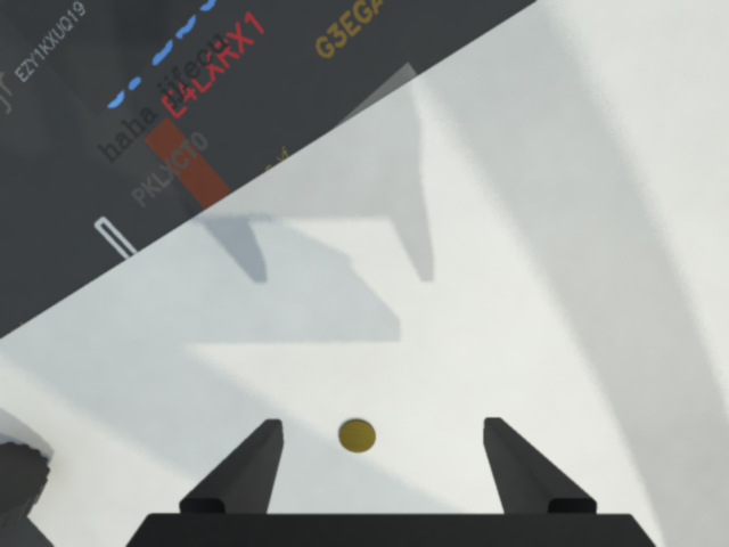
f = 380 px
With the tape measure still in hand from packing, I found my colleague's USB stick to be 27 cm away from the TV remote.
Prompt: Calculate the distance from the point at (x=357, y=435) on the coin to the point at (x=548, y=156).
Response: 18.6 cm

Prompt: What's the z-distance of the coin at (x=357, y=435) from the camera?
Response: 23 cm

